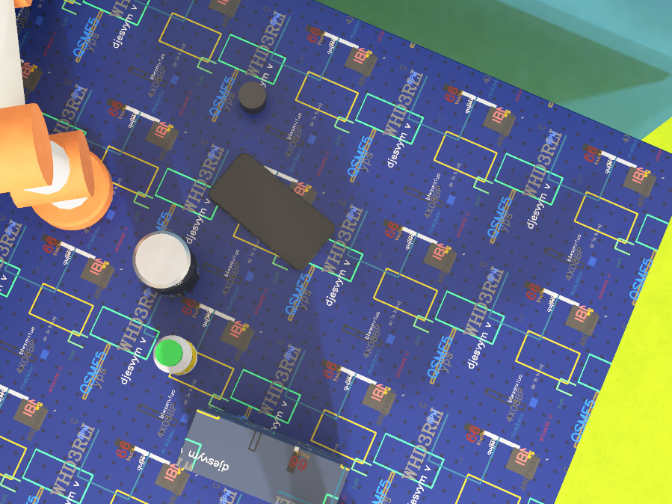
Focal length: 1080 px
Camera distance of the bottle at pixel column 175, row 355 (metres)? It's 1.203 m away.
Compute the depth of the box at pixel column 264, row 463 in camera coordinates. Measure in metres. That's 1.098 m.
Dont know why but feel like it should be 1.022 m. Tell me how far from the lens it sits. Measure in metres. I'd estimate 1.098 m.
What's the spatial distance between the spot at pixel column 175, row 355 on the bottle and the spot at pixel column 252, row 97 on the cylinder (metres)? Approximately 0.345 m.
